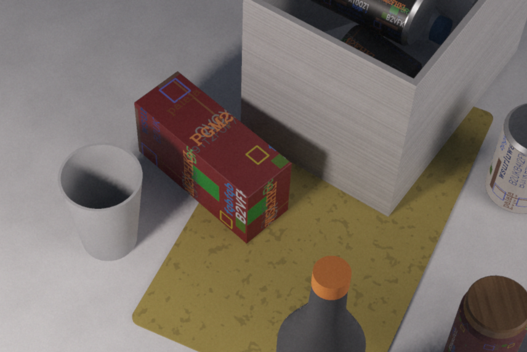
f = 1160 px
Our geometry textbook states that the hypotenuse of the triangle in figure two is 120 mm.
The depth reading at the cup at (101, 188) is 1247 mm.
